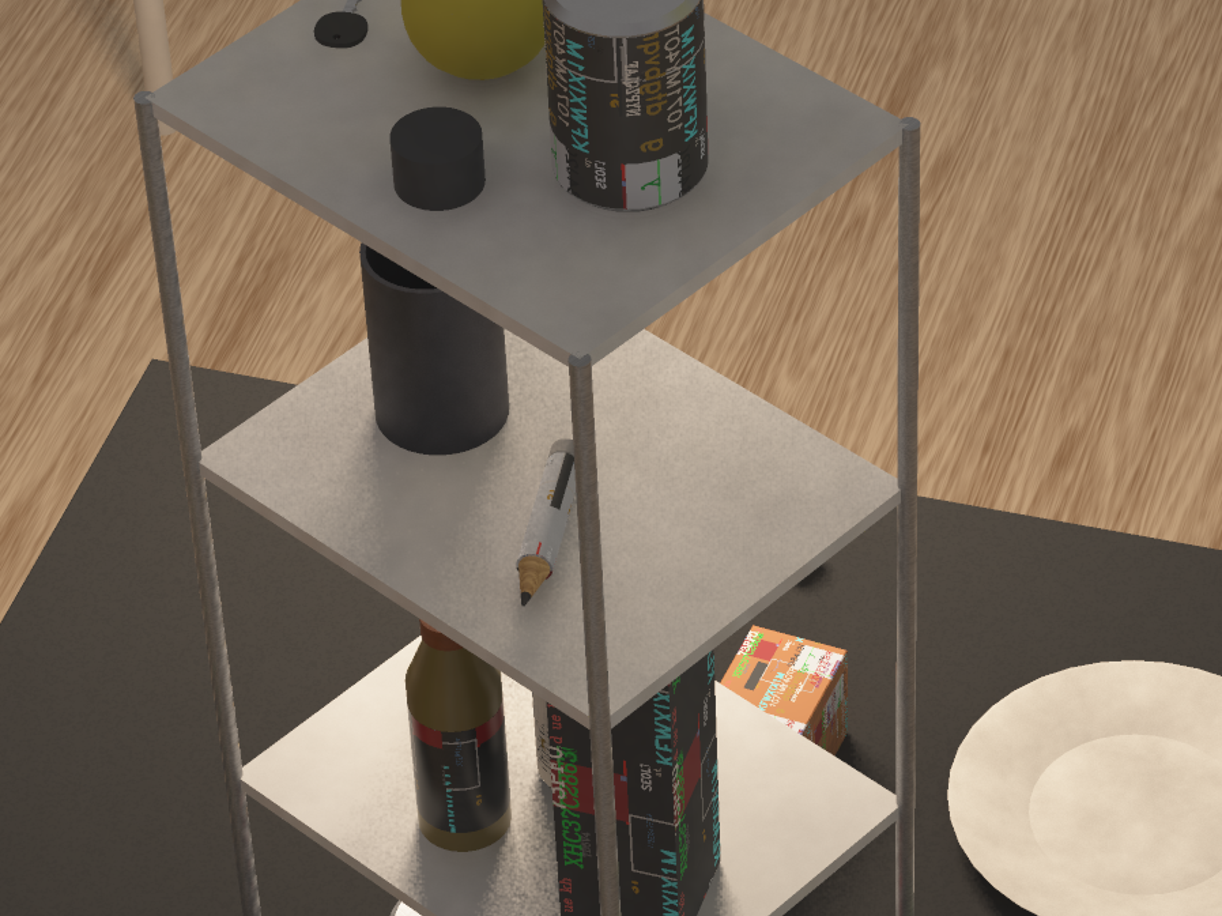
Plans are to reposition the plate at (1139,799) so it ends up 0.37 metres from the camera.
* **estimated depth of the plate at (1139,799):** 2.91 metres
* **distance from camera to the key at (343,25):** 2.31 metres
